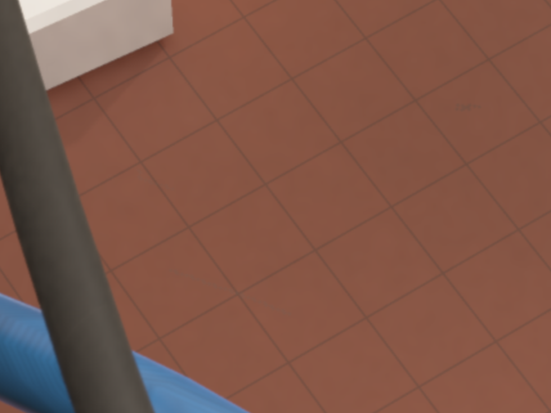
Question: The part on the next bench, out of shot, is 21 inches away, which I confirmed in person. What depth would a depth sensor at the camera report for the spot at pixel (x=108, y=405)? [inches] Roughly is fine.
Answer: 12 inches

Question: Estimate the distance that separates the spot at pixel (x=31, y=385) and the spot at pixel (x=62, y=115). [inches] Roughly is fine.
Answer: 9 inches

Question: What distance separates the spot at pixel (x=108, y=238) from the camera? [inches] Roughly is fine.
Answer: 24 inches

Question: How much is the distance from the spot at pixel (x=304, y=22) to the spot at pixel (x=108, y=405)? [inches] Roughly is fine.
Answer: 13 inches

